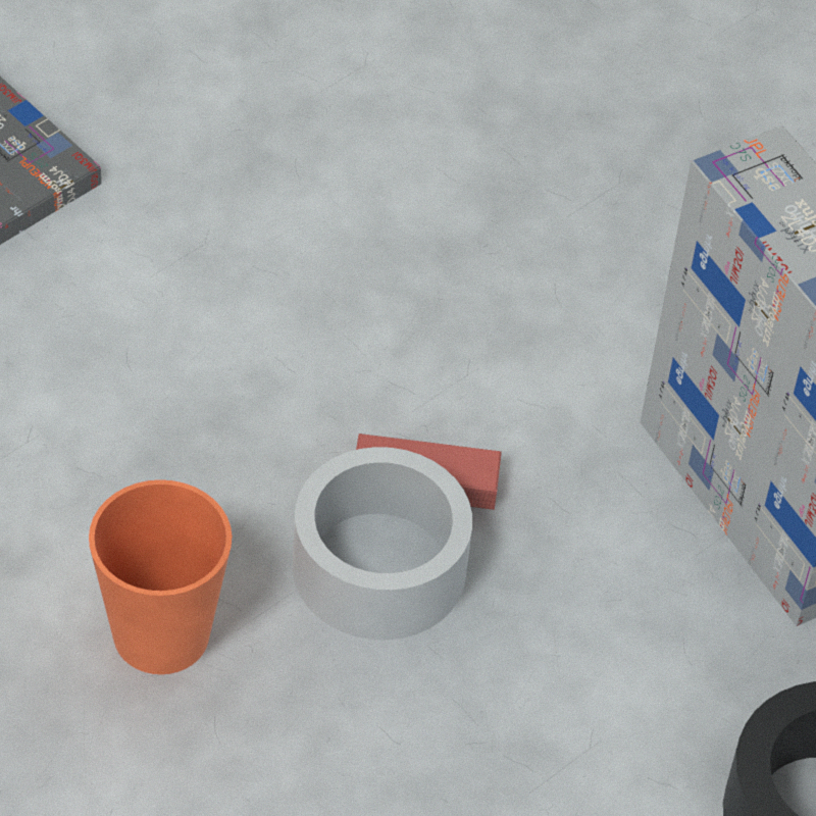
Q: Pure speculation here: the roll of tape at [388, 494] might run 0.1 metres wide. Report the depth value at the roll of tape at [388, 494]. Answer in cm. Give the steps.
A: True size ≈ 9.5 cm
Opposite edges: (294, 538), (468, 548)
Apparent size = √((468 - 294)² + (548 - 538)²) = 174 px
Focal length ≈ 2960 px
Depth = focal length · true size / apparent size = 2960 · 9.5 / 174 = 161.6 cm
